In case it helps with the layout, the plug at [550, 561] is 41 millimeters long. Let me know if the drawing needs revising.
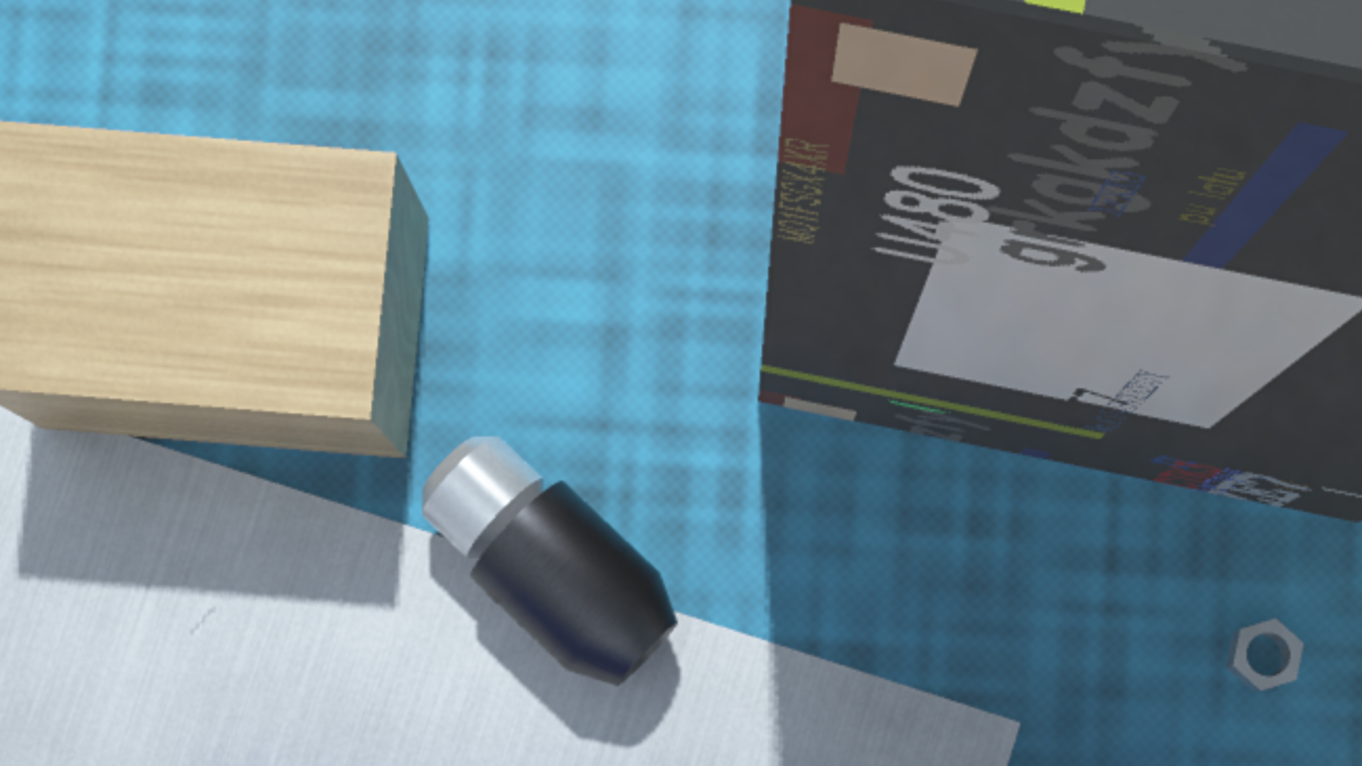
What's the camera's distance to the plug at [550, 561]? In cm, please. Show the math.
Actual size ~ 4.1 cm, as given
Edge pixels: (444, 459), (649, 655)
Apparent size = sqrt((649 - 444)**2 + (655 - 459)**2) = 284 px
Focal length ~ 2210 px
Distance = focal length * actual size / apparent size = 2210 * 4.1 / 284 = 31.9 cm
